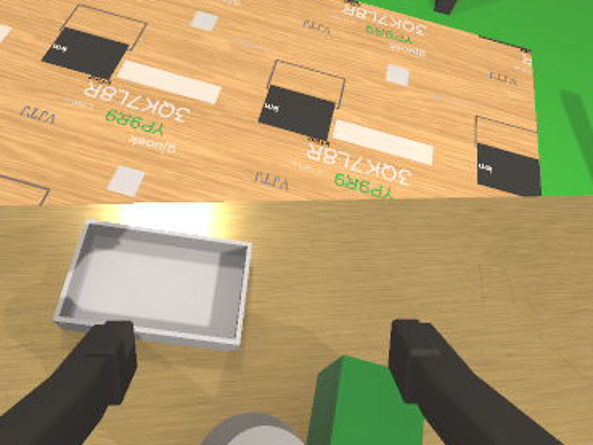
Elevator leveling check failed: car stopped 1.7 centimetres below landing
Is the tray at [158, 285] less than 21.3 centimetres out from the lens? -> No
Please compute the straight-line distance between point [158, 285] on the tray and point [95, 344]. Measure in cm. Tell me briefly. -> About 14.8 centimetres apart.
